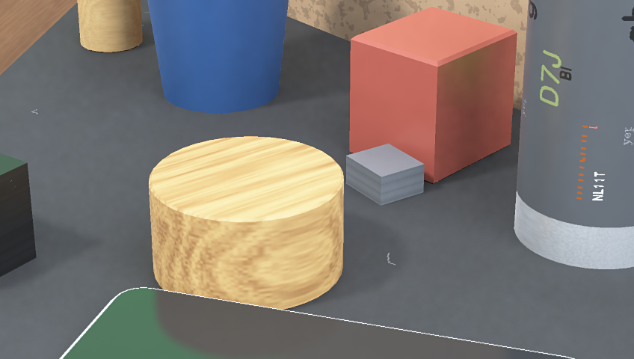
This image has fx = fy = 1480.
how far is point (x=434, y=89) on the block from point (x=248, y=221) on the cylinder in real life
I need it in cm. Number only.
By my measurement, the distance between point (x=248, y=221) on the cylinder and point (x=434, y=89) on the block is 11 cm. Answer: 11
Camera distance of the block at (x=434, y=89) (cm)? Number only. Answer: 52.1
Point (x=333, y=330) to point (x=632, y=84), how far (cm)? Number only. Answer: 11.9
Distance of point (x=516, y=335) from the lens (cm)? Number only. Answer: 44.5
